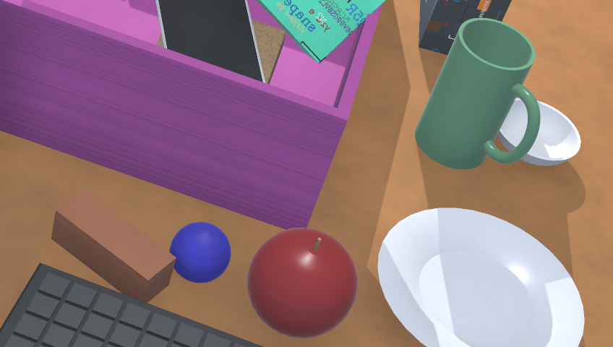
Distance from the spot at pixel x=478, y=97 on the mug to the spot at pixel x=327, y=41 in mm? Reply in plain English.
Close to 132 millimeters.
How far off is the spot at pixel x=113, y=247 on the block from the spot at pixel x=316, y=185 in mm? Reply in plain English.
Straight line: 157 millimeters.
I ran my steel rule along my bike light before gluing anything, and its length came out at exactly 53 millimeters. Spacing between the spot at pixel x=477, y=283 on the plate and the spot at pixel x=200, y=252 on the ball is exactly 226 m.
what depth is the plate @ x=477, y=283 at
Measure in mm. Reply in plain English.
About 904 millimeters from the camera.
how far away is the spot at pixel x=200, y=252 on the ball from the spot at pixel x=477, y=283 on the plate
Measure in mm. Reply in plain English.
I think there's been a mix-up: it looks like 226 millimeters, not 226 m.
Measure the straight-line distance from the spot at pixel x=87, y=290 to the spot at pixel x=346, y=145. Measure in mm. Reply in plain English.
285 millimeters or so.
